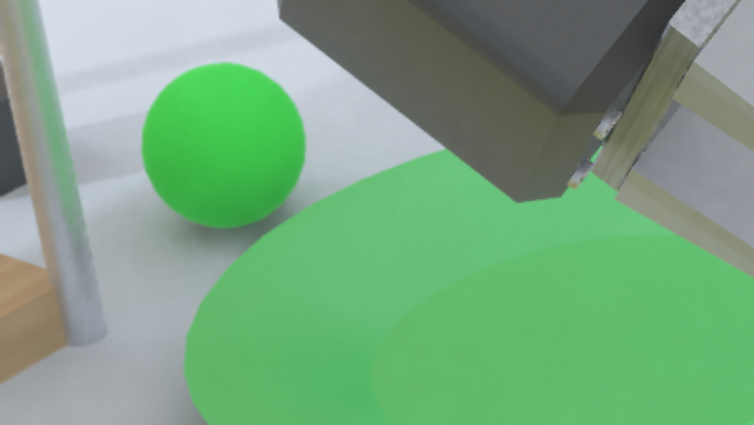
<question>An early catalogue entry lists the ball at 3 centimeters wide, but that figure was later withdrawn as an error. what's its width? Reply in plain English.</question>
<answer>In reality, the ball is 3.9 centimeters wide.</answer>
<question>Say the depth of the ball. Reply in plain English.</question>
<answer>Along the camera's viewing axis, the ball is 108.7 centimeters out.</answer>
